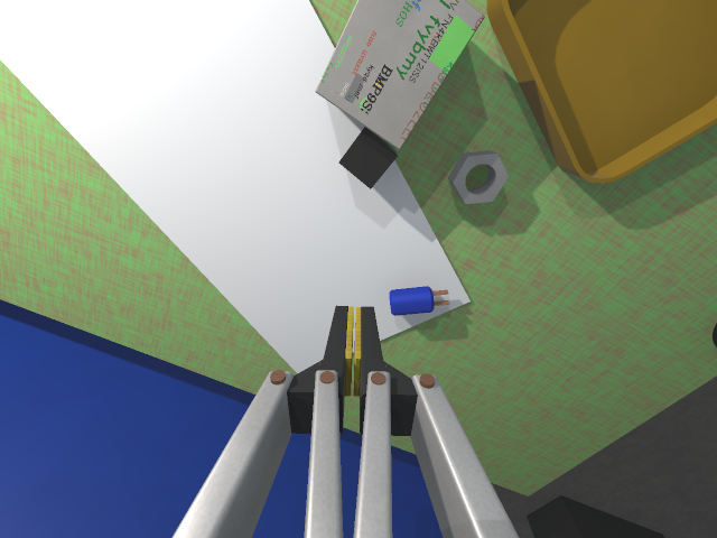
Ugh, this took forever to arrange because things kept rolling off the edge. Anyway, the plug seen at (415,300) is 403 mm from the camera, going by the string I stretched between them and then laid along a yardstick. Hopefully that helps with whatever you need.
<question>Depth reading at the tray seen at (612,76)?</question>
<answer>The depth of the tray seen at (612,76) is 302 mm.</answer>
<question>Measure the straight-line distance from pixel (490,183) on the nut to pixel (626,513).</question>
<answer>As the crow flies, pixel (490,183) on the nut to pixel (626,513) is 3194 mm.</answer>
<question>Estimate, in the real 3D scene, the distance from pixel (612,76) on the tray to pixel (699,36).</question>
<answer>Pixel (612,76) on the tray and pixel (699,36) are 75 mm apart.</answer>
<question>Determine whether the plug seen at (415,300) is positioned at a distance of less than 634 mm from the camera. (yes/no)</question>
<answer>Yes.</answer>
